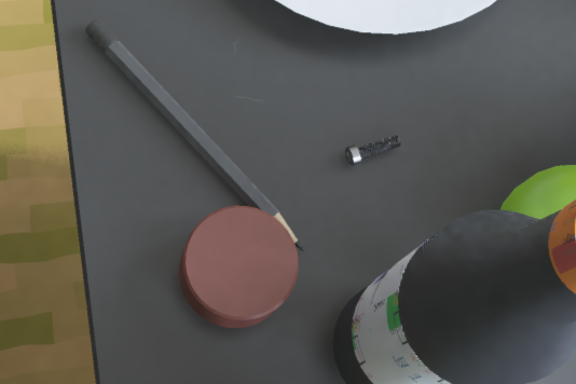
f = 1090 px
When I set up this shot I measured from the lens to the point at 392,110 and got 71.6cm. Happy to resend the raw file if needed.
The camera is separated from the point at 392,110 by 71.6cm.
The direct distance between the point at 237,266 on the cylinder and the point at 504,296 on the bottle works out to 22.4cm.
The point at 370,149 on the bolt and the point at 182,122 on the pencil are 12cm apart.
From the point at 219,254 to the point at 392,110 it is 16.1cm.
